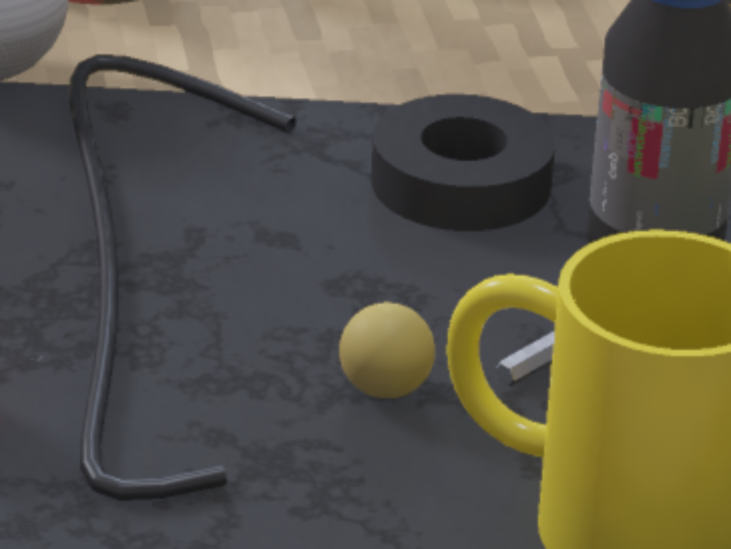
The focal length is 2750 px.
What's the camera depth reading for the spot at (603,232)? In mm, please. about 975 millimeters
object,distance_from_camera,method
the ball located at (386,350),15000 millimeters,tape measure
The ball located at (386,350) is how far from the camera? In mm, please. It looks closer to 884 millimeters, so I'd double-check that 15000 millimeters.
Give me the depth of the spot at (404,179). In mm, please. about 990 millimeters
